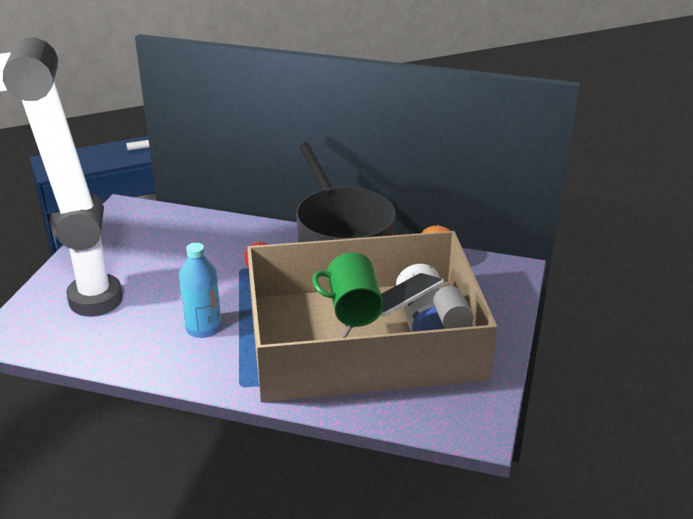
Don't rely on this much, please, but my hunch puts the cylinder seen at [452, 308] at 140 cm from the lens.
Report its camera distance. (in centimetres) 152
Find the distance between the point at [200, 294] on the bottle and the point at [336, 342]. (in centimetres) 29
